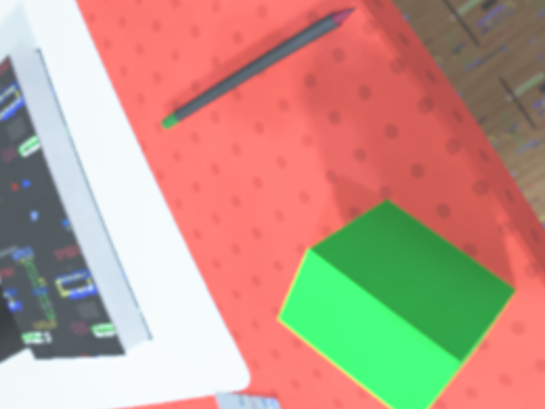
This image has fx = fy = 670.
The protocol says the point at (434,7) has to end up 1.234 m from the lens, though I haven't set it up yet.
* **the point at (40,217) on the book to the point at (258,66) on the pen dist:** 0.207 m
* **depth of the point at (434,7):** 1.003 m
